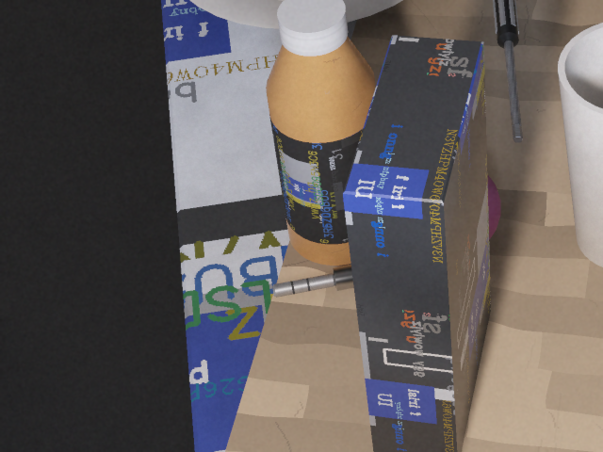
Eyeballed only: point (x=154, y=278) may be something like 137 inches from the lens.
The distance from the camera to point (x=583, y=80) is 28 inches.
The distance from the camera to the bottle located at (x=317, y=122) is 28 inches.
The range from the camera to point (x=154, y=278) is 80 inches.
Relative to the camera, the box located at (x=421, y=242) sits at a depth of 23 inches.
